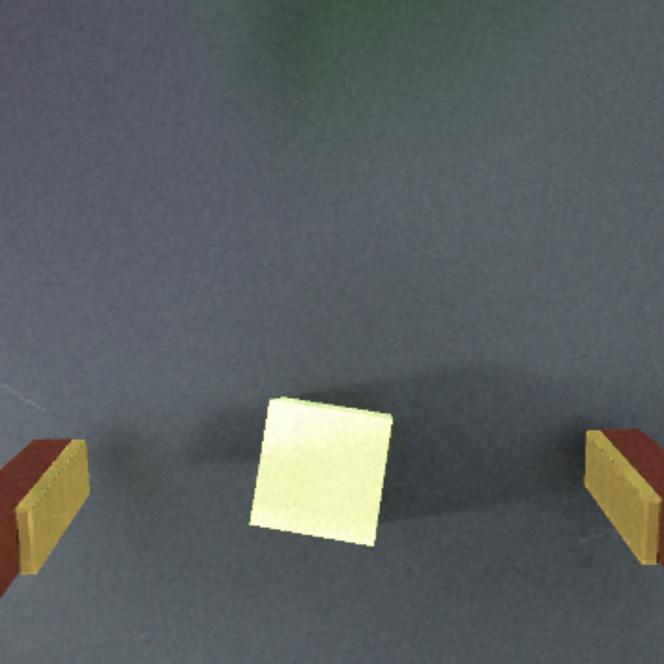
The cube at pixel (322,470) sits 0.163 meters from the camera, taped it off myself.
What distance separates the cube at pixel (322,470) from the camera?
The depth at the cube at pixel (322,470) is 0.163 meters.

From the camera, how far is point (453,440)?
Point (453,440) is at a depth of 0.185 meters.

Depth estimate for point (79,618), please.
The camera sees point (79,618) at a depth of 0.188 meters.

